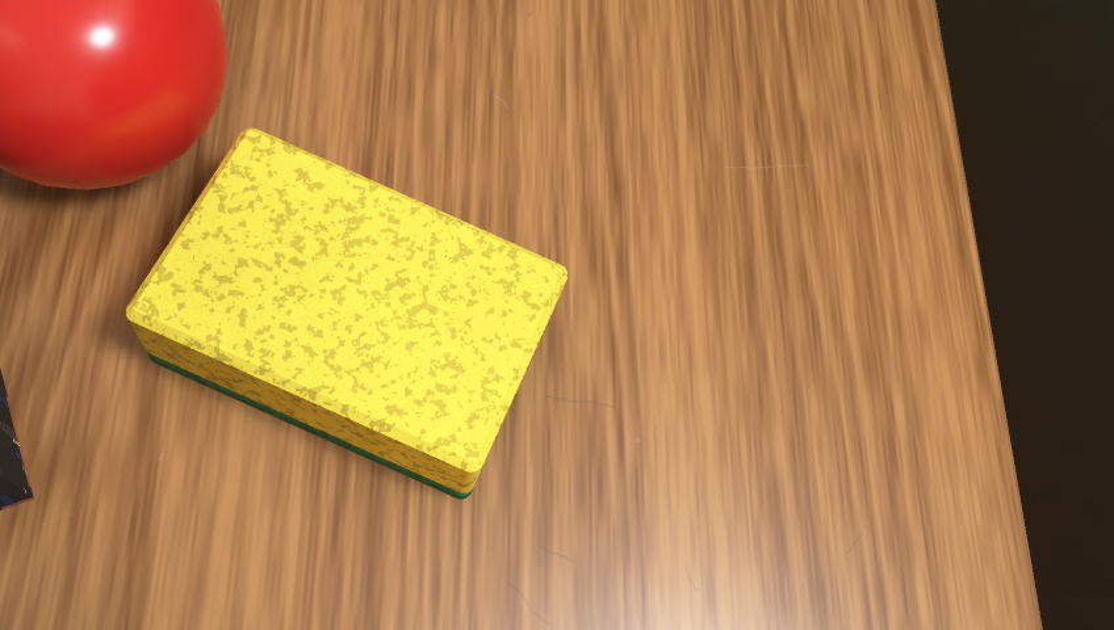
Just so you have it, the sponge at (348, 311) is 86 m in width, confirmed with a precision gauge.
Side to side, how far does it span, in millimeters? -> I think there's been a mix-up: it looks like 86 millimeters, not 86 m.
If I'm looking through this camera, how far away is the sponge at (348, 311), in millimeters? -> 242 millimeters.
